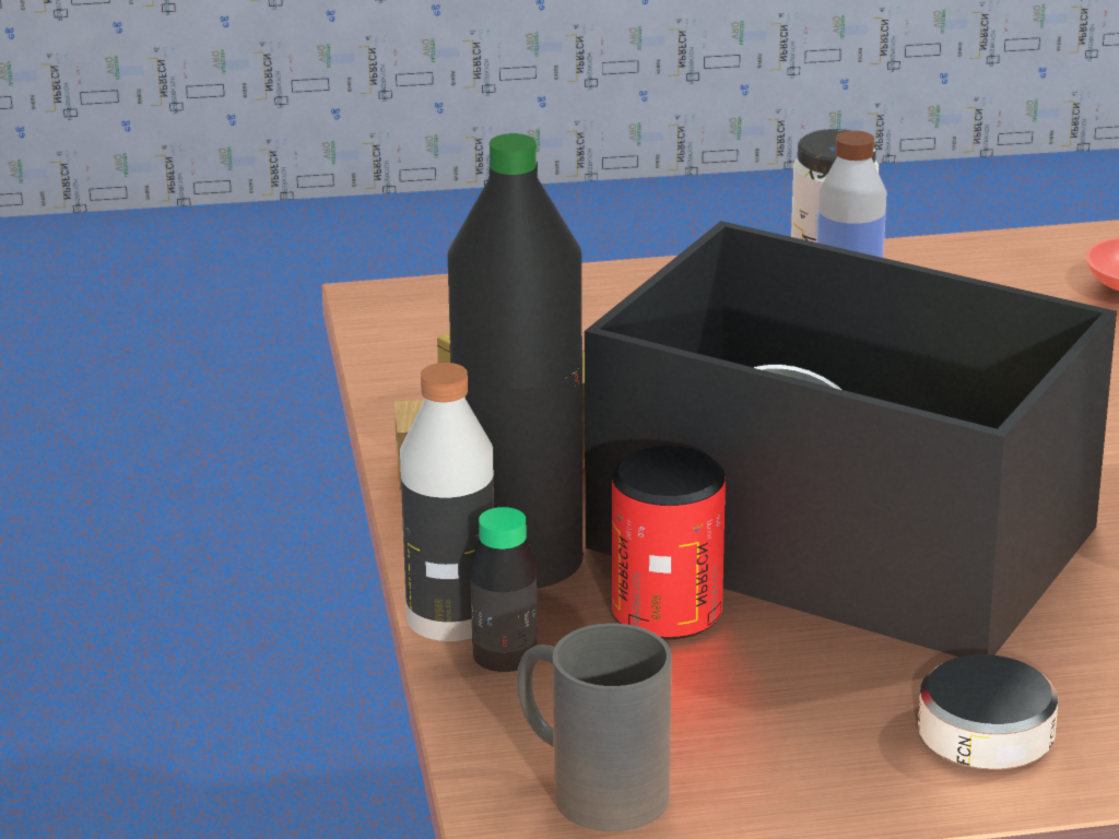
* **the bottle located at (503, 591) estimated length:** 0.11 meters
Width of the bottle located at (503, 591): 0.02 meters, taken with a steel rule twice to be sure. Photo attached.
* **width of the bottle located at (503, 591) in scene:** 0.02 meters
